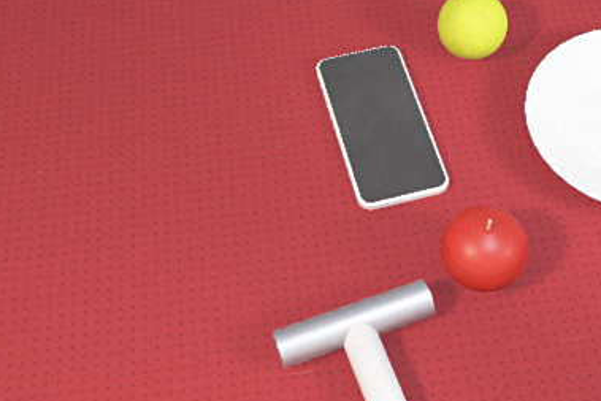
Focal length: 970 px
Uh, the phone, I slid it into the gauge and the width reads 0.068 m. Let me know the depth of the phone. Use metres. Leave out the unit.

0.727

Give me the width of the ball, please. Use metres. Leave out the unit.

0.052

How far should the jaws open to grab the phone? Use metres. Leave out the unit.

0.068

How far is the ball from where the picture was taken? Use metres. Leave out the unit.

0.728

